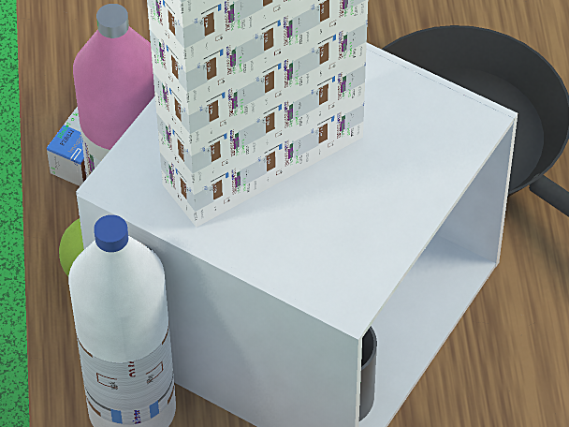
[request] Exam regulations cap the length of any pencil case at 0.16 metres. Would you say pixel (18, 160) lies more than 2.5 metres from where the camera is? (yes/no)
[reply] yes
